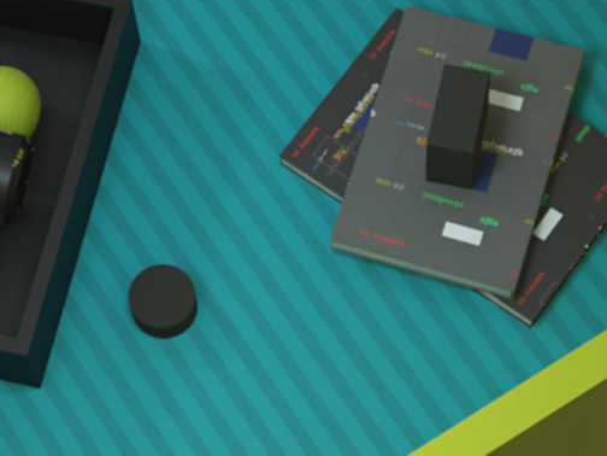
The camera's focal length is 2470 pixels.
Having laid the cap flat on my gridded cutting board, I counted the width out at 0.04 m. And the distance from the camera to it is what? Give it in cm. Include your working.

Physical size ~ 4.0 cm (as stated)
Edges: (130, 309), (195, 293)
Size in the image = sqrt((195 - 130)**2 + (309 - 293)**2) = 67 px
Depth = focal length * physical size / size in the image = 2470 * 4.0 / 67 = 147.5 cm
